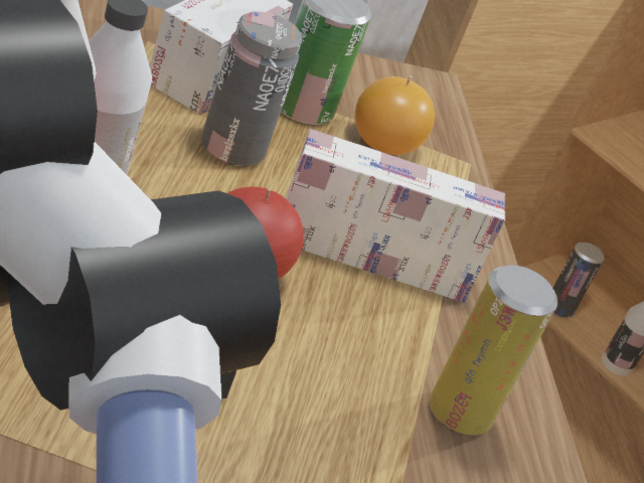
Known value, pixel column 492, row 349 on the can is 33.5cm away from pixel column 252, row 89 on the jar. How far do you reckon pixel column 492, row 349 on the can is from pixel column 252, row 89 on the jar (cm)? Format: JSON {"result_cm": 33.5}
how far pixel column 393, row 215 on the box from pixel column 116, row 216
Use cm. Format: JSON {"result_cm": 44.2}
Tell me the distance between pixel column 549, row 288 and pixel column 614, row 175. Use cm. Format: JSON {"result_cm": 147.5}
